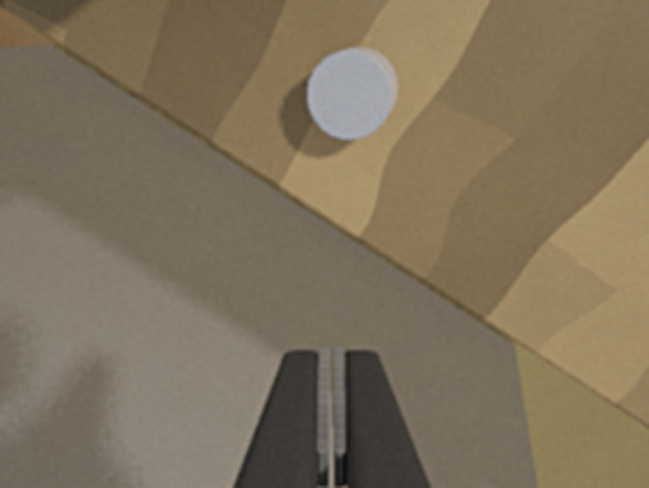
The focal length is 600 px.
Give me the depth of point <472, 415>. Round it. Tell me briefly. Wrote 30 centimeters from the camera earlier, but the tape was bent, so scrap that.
Close to 82 centimeters.

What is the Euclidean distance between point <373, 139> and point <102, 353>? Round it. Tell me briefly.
About 43 centimeters apart.

